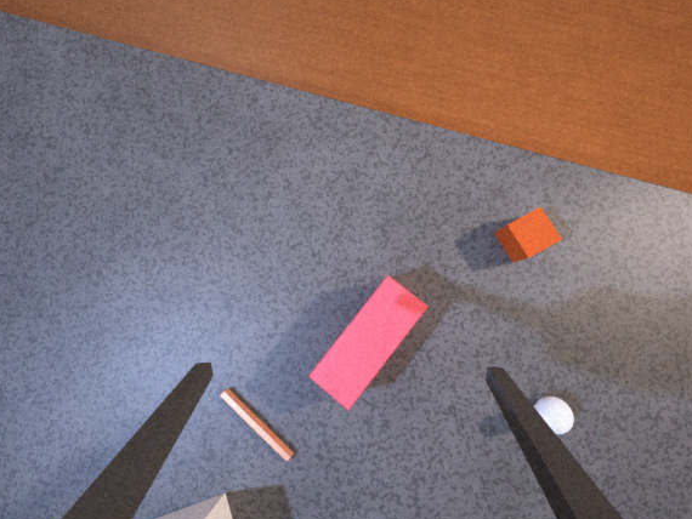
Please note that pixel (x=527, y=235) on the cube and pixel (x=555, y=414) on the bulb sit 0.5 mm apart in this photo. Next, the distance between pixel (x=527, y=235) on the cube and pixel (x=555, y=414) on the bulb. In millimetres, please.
That 0.5 mm doesn't fit this picture. I'd estimate 127 mm.
